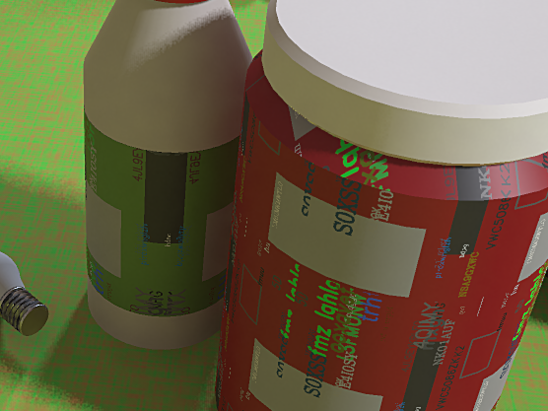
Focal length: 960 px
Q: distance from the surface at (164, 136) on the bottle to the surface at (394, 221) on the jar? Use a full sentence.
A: The direct distance between the surface at (164, 136) on the bottle and the surface at (394, 221) on the jar works out to 8.4cm.
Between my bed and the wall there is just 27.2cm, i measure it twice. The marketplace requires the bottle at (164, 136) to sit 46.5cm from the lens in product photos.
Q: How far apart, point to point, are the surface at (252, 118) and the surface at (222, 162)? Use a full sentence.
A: The 3D distance between the surface at (252, 118) and the surface at (222, 162) comes to 5.6cm.
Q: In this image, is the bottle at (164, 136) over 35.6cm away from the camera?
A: No.
